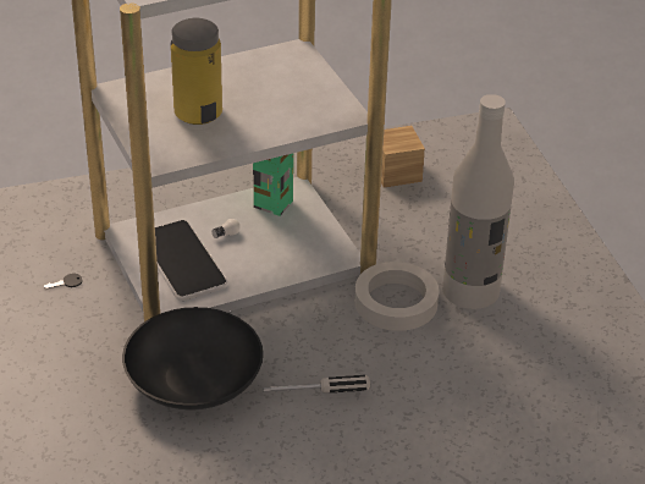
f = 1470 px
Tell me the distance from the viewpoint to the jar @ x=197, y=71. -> ~1.75 meters
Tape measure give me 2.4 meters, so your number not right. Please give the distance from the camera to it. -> 2.4 meters
